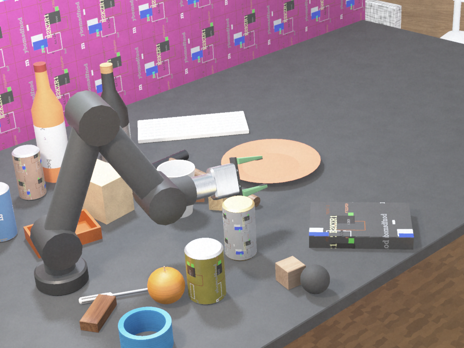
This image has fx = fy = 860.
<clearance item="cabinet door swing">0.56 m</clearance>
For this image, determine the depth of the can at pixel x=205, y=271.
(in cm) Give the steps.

Actual span ≈ 7.2 cm
Opposite edges: (186, 272), (224, 270)
Apparent span = √((224 - 186)² + (272 - 270)²) = 38 px
Depth = focal length × actual span / apparent span = 860 × 7.2 / 38 = 162.9 cm
